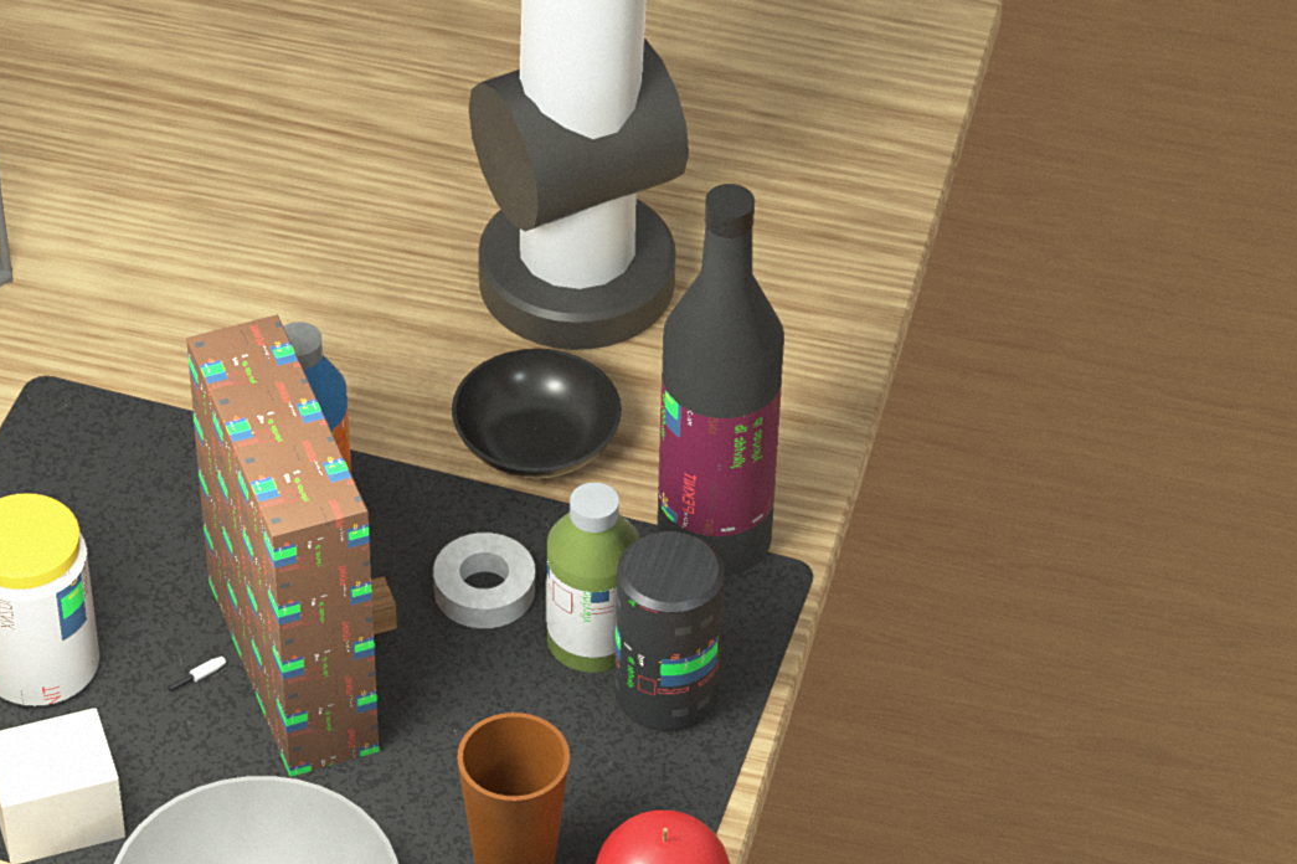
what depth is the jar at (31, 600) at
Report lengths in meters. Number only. 2.47
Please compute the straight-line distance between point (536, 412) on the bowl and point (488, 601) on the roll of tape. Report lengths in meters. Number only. 0.18
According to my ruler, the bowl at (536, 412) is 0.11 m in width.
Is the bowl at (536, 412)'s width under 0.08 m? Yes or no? no
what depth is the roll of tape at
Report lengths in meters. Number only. 2.53
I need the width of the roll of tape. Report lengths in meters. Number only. 0.06
